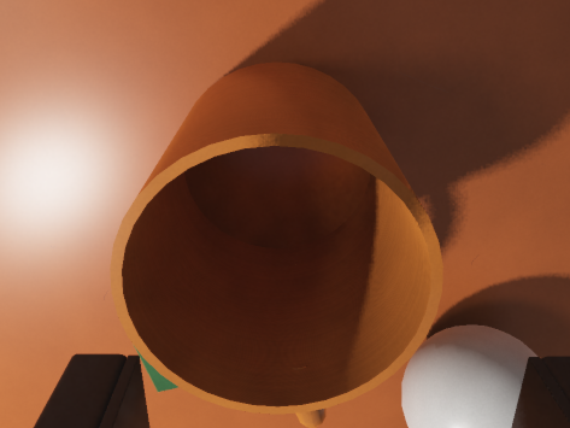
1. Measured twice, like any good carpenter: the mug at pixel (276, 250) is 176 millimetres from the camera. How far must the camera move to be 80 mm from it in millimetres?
96 mm
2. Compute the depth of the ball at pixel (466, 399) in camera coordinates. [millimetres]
158 mm
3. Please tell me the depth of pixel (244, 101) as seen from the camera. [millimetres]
110 mm
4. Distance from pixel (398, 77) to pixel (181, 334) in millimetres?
98 mm
